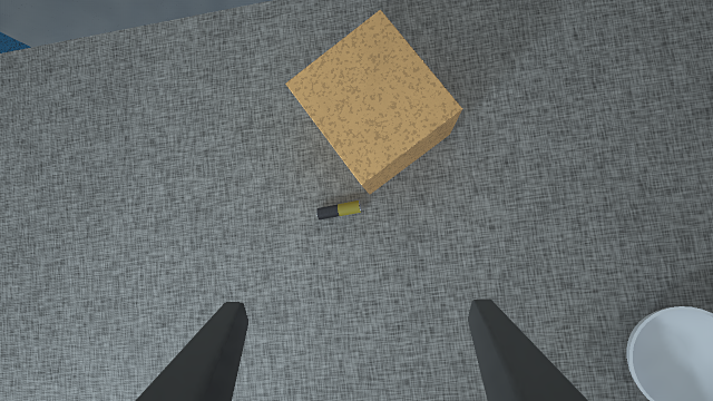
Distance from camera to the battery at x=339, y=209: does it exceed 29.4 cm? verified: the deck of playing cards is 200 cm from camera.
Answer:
yes
